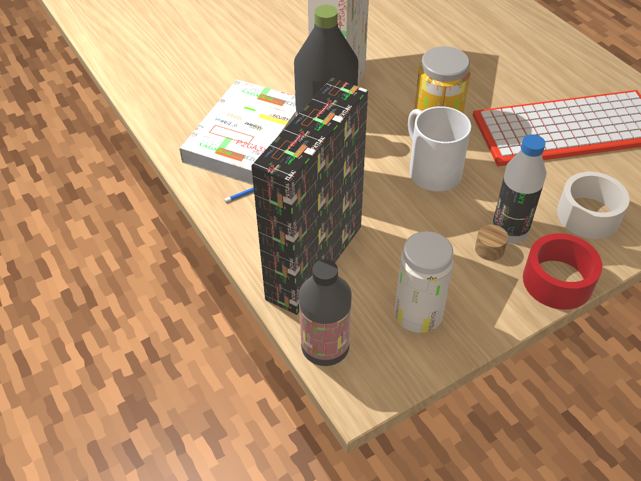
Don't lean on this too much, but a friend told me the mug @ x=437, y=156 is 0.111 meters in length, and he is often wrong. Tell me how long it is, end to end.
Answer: 0.131 meters or so.
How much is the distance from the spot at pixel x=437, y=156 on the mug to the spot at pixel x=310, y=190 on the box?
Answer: Looks like 0.305 meters.
